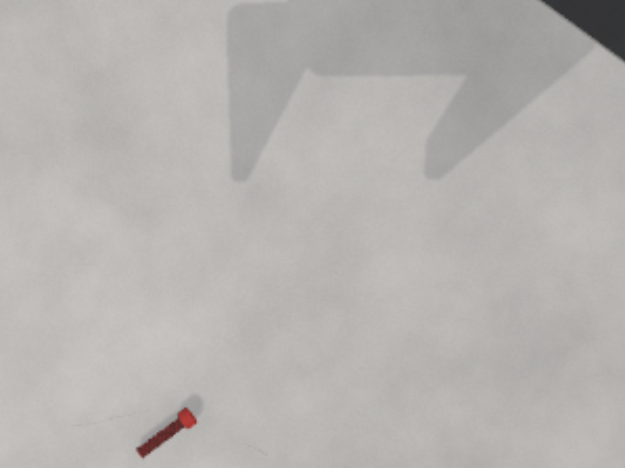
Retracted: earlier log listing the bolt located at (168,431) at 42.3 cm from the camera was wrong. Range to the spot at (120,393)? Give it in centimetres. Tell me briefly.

The range from the camera to the spot at (120,393) is 26 cm.

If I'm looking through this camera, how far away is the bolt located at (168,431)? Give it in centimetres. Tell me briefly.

The range from the camera to the bolt located at (168,431) is 25.8 cm.

